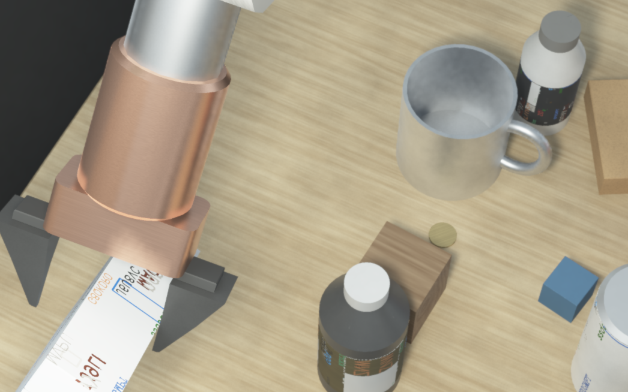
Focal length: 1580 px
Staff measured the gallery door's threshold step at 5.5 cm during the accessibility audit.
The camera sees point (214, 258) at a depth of 120.1 cm.
